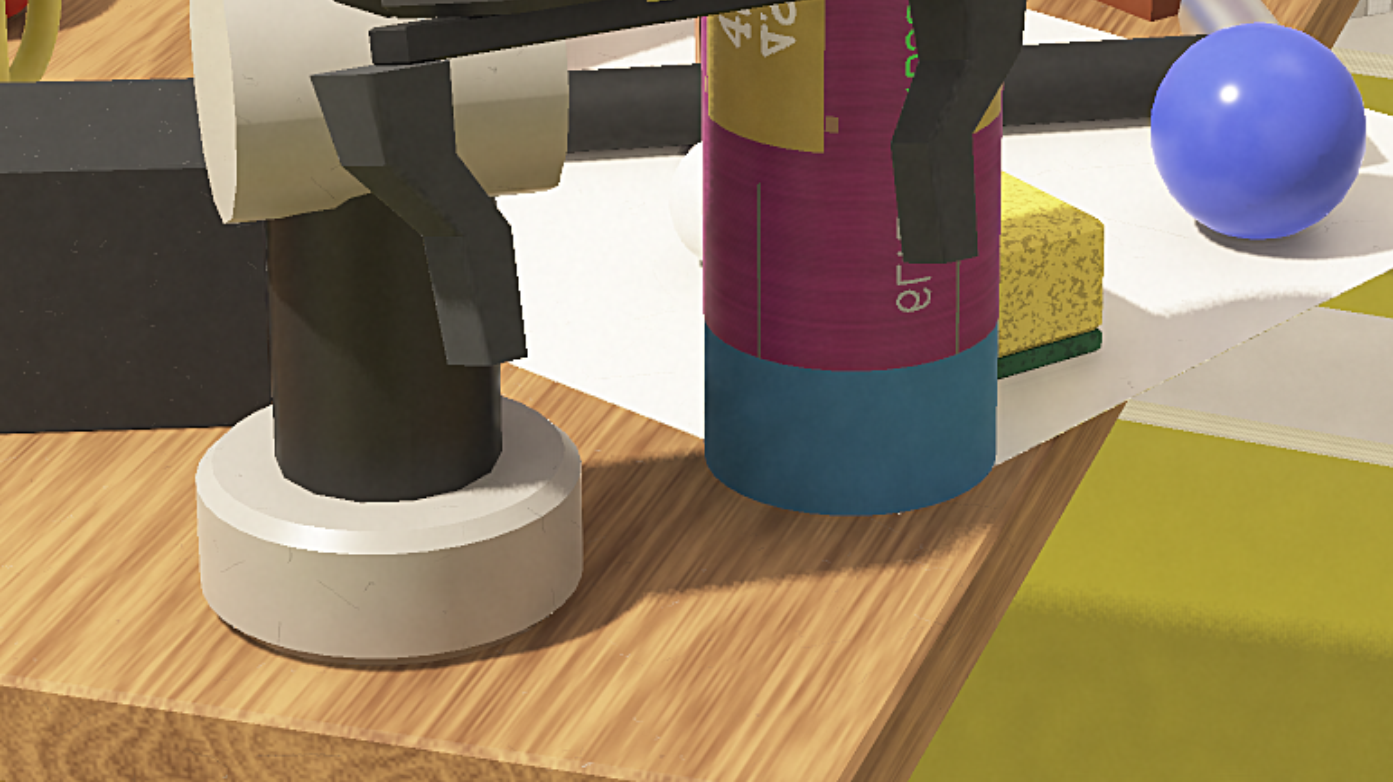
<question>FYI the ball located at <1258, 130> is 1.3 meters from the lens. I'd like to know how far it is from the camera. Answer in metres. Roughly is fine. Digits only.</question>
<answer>1.3</answer>
